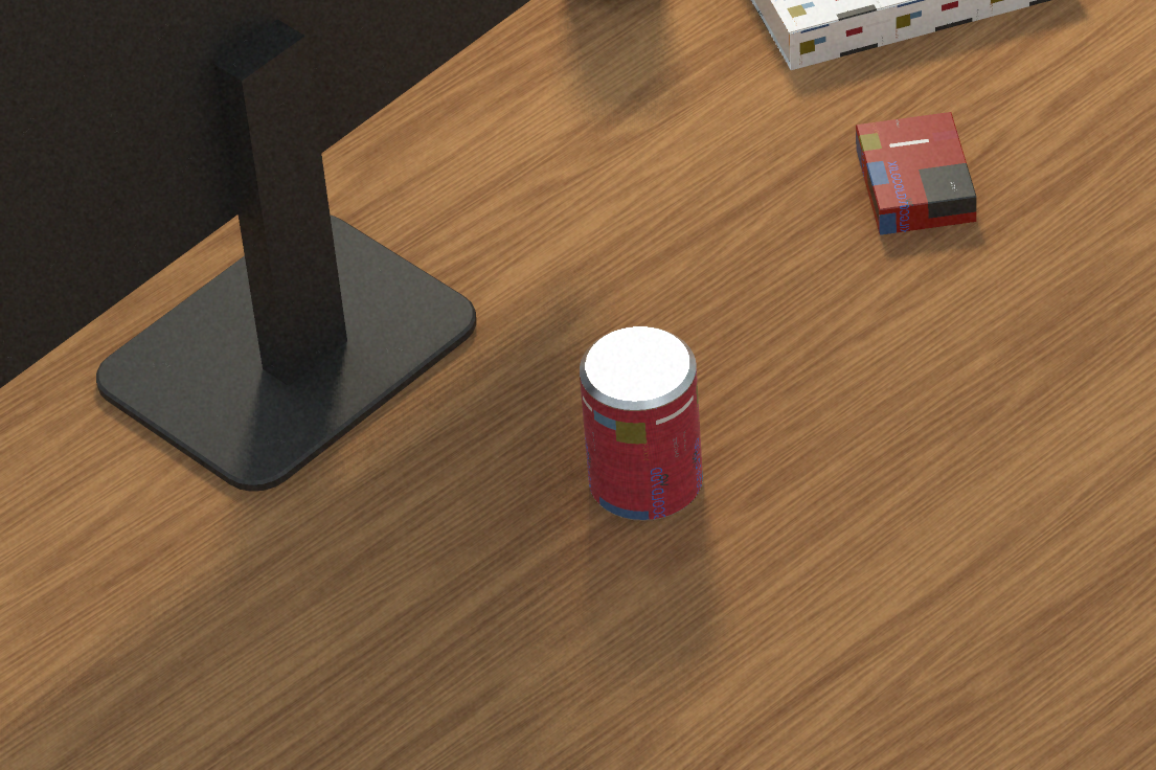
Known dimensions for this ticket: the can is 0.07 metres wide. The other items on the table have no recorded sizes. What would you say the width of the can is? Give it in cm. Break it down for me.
Physical size: about 7.0 cm (your figure)
Answer: 7.0 cm
